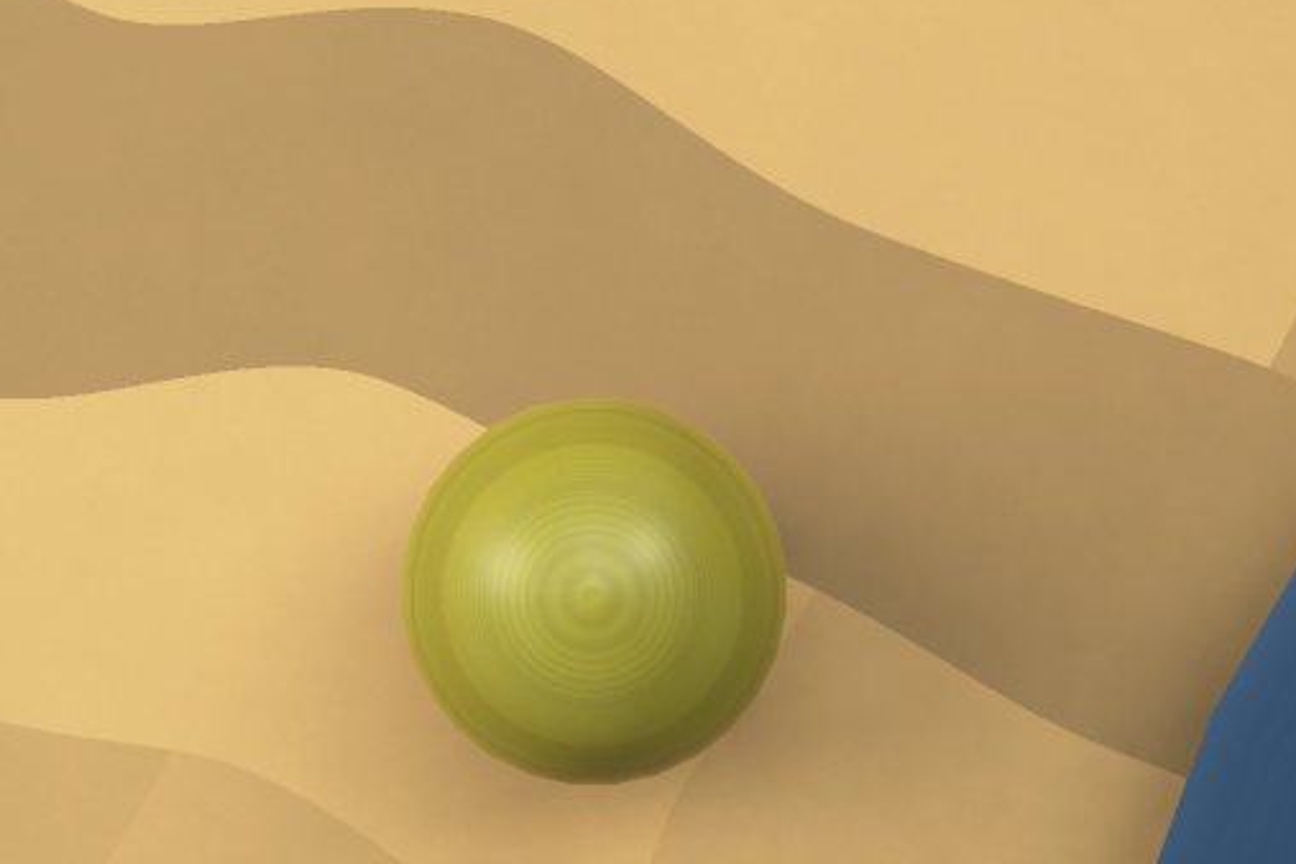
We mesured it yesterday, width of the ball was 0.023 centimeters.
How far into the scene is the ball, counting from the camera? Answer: approximately 30.9 centimeters
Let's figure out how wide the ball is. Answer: About 3.5 centimeters, going by the photo. Is 0.023 centimeters a typo?
